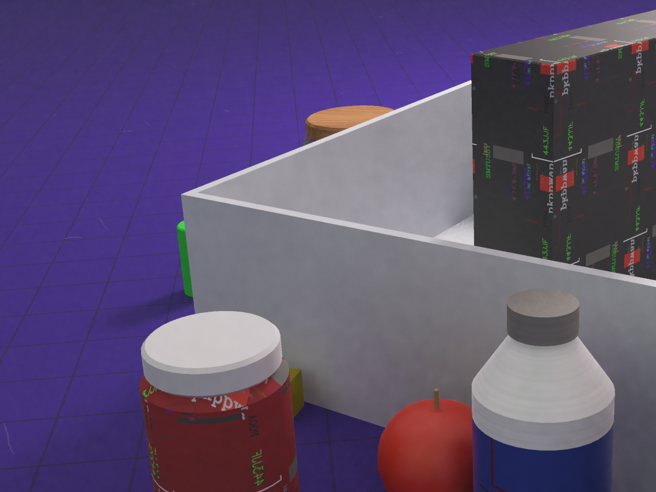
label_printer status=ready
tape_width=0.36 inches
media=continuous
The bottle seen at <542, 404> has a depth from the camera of 17.2 inches.
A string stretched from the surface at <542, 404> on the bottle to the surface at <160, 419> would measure 6.8 inches.
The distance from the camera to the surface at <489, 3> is 84.2 inches.
